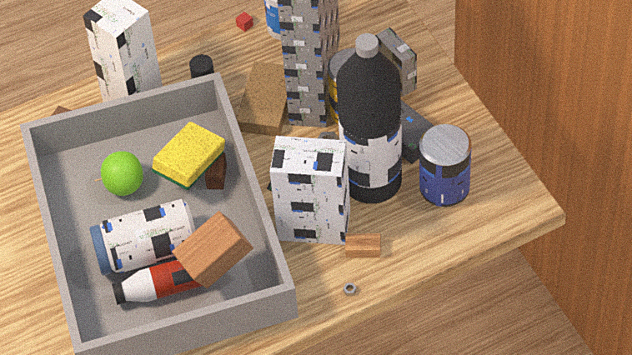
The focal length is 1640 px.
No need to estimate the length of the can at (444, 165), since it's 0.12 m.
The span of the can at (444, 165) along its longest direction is 0.12 m.
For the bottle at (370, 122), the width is 0.08 m.
